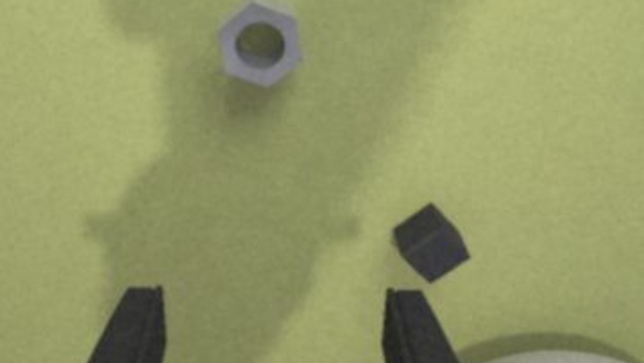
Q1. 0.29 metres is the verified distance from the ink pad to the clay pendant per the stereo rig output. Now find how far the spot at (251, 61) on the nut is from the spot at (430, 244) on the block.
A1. 0.12 metres.

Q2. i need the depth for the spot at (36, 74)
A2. 0.28 metres.

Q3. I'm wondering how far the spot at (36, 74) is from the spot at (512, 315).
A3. 0.27 metres.

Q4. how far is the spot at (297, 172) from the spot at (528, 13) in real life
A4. 0.12 metres.

